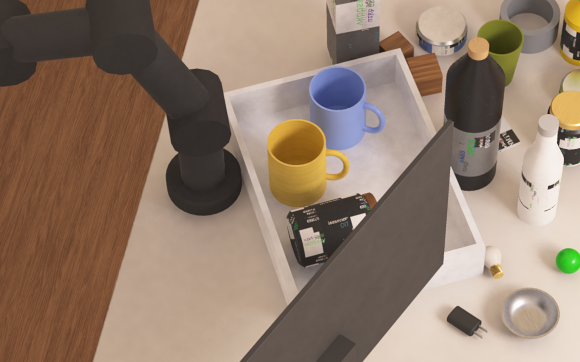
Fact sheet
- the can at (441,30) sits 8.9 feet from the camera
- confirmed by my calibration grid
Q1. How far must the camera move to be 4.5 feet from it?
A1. It works out to 4.4 feet.

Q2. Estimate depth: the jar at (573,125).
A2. Depth: 8.3 feet.

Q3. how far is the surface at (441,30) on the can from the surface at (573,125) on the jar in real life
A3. I get 0.9 feet.

